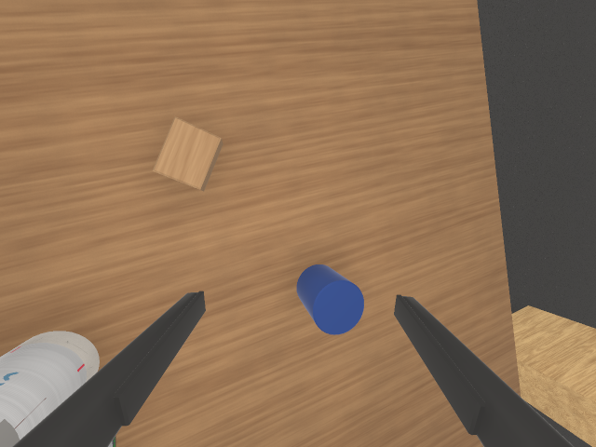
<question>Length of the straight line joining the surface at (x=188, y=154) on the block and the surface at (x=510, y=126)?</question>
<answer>185.7 cm</answer>
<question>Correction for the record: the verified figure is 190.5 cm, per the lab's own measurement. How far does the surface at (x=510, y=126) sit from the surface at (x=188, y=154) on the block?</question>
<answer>190.5 cm</answer>
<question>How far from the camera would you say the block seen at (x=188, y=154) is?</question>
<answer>16.3 cm</answer>
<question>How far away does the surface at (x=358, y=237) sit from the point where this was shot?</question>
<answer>22.9 cm</answer>
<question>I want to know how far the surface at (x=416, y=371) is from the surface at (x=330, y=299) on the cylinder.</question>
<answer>19.3 cm</answer>
